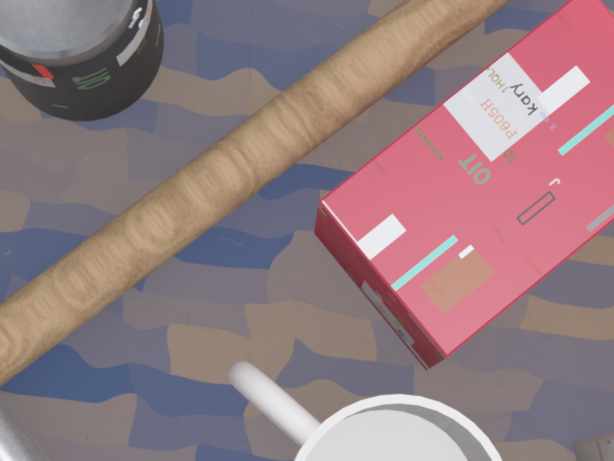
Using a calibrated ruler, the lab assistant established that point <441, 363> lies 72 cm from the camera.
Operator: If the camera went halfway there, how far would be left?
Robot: 36 cm
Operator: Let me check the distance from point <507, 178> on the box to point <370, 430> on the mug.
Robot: 13.8 cm
